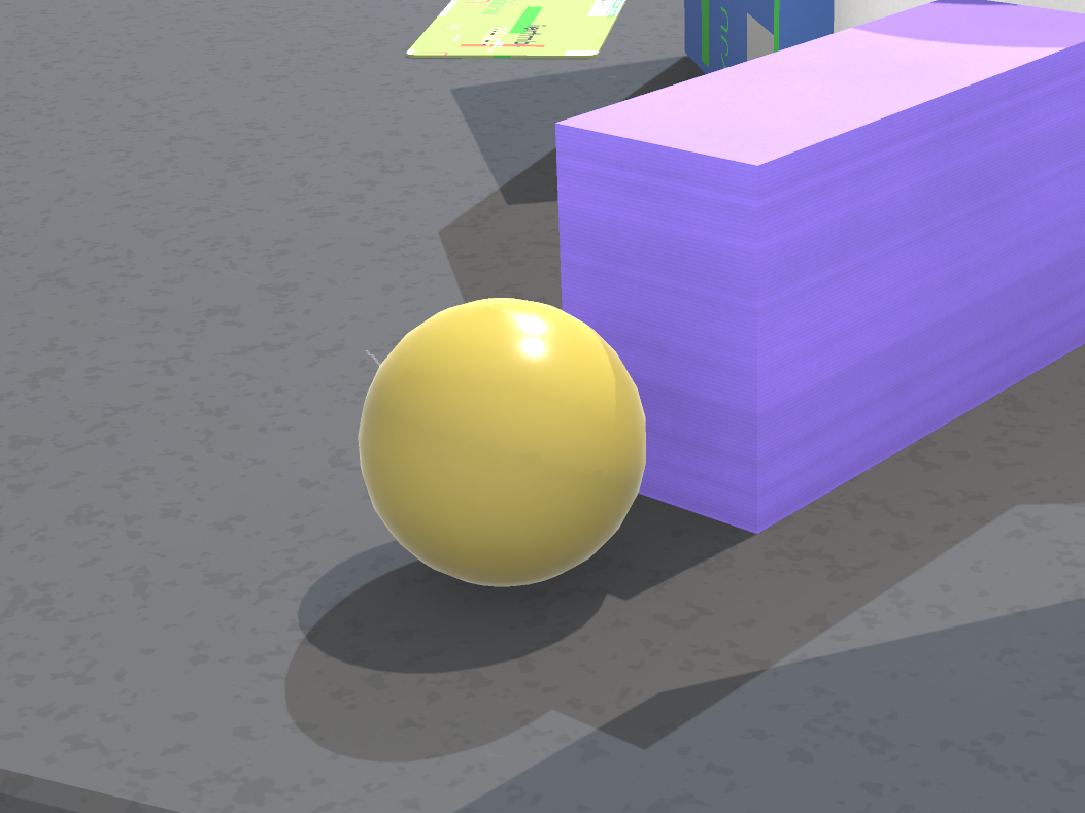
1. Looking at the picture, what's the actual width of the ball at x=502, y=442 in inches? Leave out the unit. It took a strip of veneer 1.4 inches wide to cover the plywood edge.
1.5
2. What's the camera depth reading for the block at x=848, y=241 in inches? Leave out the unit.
12.1
